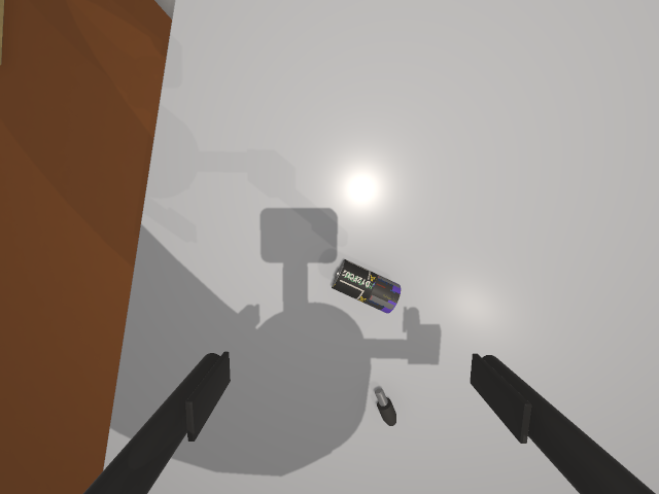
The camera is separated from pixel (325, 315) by 22.2 cm.
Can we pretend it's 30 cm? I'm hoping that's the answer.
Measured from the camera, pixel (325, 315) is 22.2 cm away.
